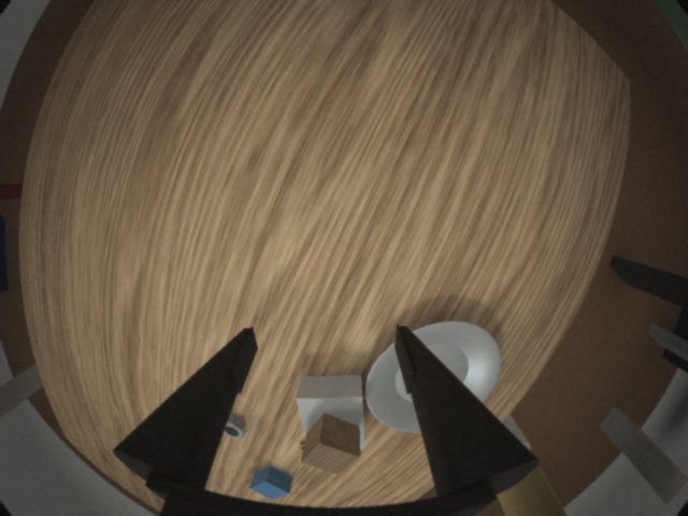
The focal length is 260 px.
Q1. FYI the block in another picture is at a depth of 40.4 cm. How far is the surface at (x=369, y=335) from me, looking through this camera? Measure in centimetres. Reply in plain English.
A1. The depth of the surface at (x=369, y=335) is 25.1 cm.

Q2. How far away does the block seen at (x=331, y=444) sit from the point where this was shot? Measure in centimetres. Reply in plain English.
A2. The distance from the camera to the block seen at (x=331, y=444) is 19.1 cm.

